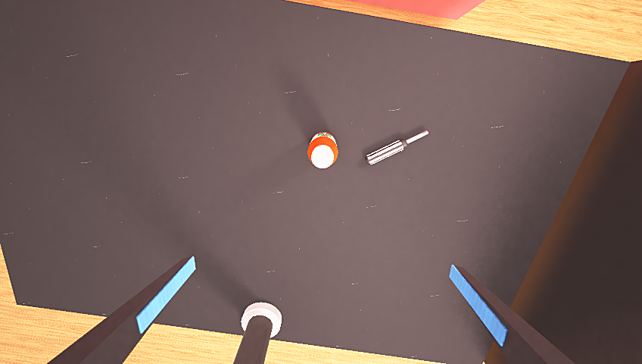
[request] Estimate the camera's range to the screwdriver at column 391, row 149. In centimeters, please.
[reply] 42.2
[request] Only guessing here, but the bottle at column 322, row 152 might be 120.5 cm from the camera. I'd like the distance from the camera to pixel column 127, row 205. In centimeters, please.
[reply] 48.2
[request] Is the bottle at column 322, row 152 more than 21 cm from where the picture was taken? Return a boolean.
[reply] true
